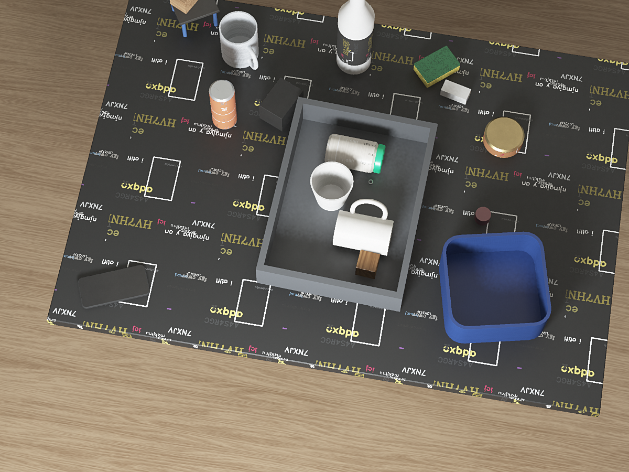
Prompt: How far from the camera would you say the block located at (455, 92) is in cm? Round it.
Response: ~324 centimeters.

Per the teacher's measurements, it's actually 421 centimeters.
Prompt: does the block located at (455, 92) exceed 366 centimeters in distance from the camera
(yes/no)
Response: Yes.

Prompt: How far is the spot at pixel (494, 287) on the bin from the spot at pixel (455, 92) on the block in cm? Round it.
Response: ~58 centimeters.

